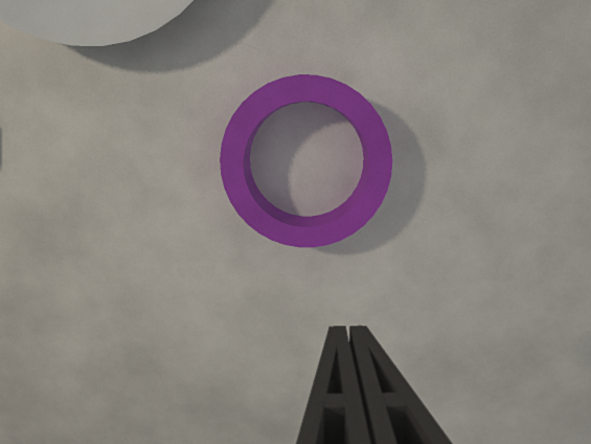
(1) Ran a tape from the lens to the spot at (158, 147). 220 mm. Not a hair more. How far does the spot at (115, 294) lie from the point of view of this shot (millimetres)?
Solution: About 255 mm
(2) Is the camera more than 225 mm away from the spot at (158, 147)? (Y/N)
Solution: N
